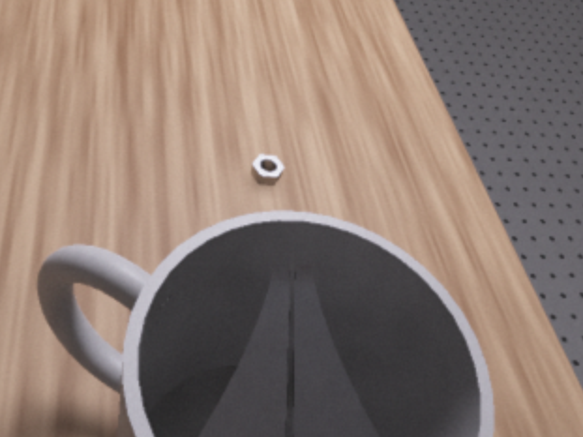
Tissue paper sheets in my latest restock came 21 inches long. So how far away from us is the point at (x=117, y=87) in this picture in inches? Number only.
12.1

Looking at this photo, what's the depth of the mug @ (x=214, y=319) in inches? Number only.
7.6

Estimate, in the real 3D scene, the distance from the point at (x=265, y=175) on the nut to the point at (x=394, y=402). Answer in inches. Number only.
5

